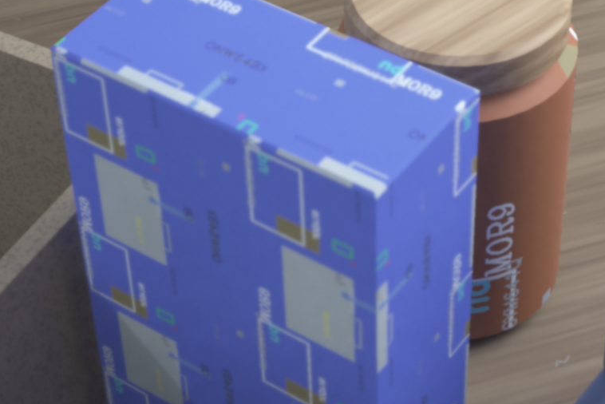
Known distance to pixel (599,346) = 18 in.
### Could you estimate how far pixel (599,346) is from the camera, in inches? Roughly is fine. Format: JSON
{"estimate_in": 18}

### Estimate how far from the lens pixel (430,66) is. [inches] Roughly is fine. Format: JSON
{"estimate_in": 16}

